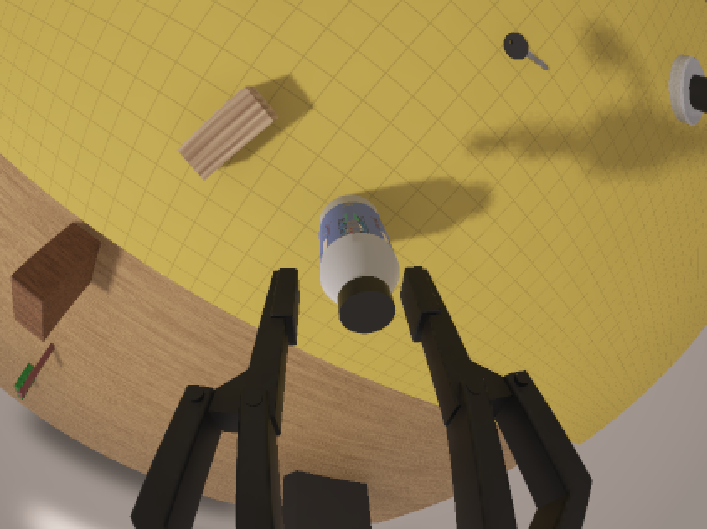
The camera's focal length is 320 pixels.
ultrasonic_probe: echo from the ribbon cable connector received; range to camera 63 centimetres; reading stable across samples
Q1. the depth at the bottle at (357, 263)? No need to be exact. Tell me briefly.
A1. The distance from the camera to the bottle at (357, 263) is 17 centimetres.

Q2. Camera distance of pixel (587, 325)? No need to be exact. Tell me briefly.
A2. Measured from the camera, pixel (587, 325) is 38 centimetres away.

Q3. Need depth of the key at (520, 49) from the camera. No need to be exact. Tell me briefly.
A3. The key at (520, 49) sits 18 centimetres from the camera.

